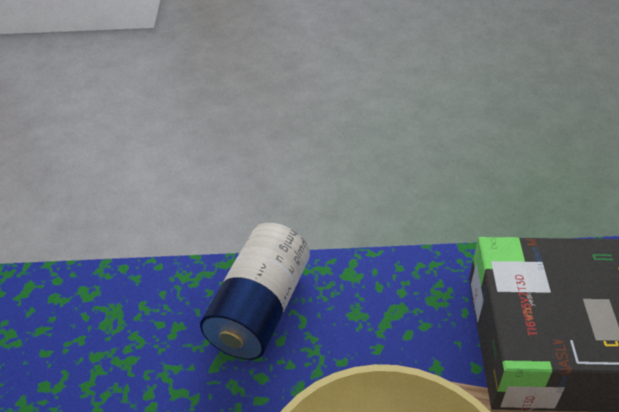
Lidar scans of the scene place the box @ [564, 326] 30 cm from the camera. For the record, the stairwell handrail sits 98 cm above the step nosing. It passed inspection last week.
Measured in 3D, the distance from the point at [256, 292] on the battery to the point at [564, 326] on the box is 13.9 cm.
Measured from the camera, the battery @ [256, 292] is 32 cm away.
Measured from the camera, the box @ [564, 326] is 30 cm away.
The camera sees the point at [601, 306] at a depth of 30.7 cm.
